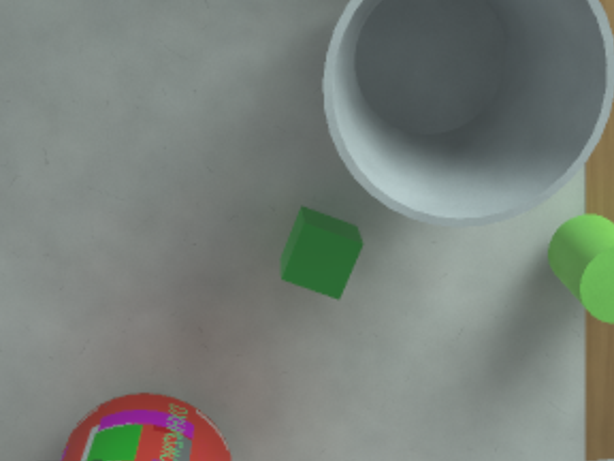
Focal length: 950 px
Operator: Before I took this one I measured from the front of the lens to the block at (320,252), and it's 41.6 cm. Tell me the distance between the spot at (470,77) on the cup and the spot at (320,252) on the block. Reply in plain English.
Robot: It comes to 10.2 cm.
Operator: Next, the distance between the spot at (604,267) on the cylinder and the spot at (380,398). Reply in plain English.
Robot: 13 cm
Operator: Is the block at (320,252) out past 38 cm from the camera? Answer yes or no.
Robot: yes
